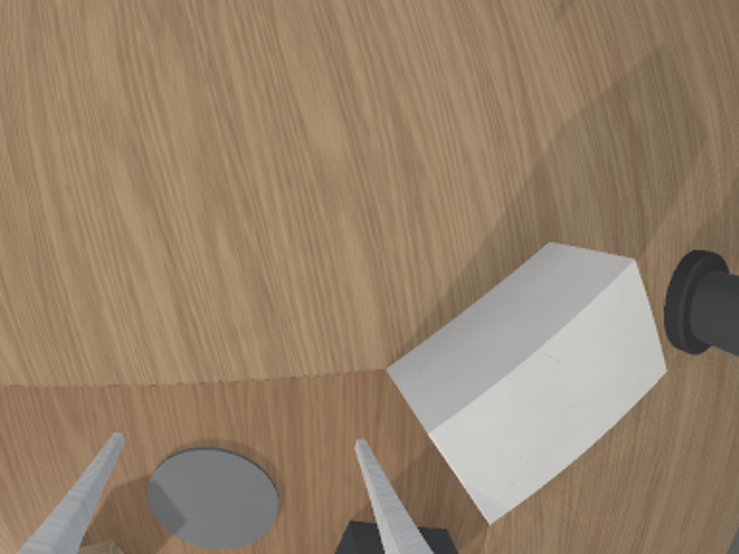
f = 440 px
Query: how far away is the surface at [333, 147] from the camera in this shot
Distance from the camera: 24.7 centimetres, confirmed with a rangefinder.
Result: 24.7 centimetres
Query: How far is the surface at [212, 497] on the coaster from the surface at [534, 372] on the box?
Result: ~22.1 centimetres
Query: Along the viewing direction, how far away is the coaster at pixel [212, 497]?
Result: ~26.4 centimetres
